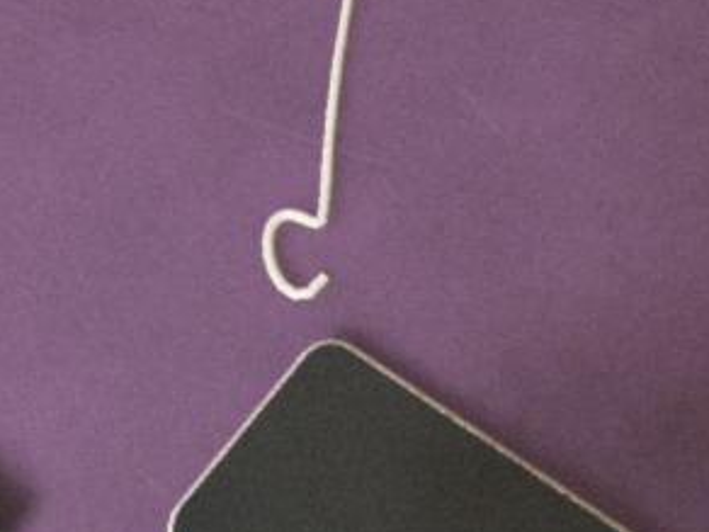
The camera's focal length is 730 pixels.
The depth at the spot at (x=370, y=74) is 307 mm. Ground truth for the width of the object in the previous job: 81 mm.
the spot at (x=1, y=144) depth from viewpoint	311 mm
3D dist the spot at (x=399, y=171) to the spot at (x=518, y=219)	50 mm
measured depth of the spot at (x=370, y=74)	307 mm
